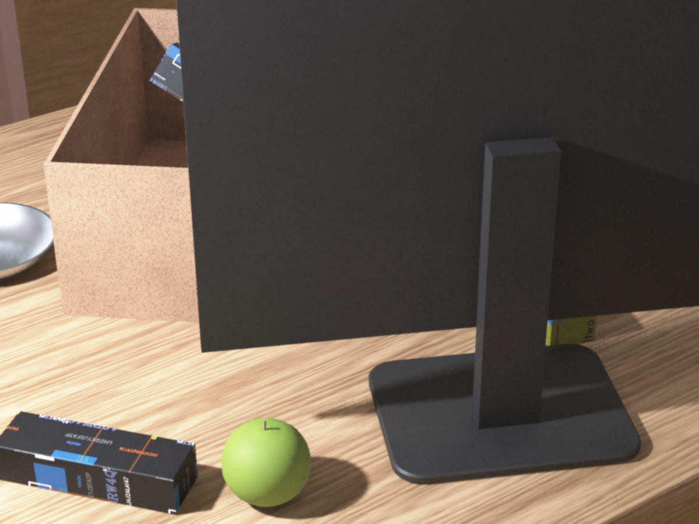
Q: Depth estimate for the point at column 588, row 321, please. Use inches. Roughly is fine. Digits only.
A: 56
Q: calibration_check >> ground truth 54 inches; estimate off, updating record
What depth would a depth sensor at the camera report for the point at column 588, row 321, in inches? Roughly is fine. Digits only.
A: 54
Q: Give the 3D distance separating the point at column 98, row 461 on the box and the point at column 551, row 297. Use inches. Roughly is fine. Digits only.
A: 16
